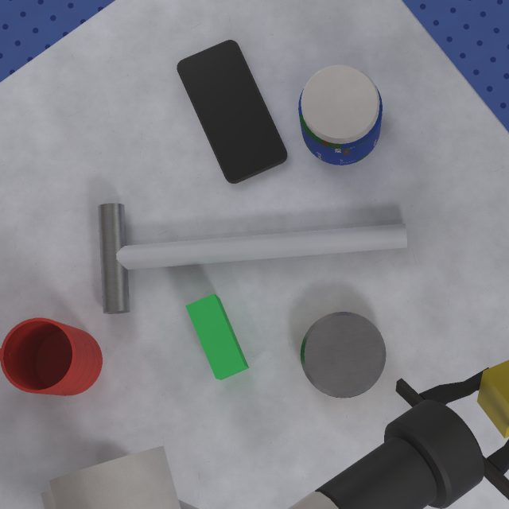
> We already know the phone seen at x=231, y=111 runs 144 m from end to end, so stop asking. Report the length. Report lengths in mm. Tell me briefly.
About 144mm, going by the photo. Is 144 m a typo?
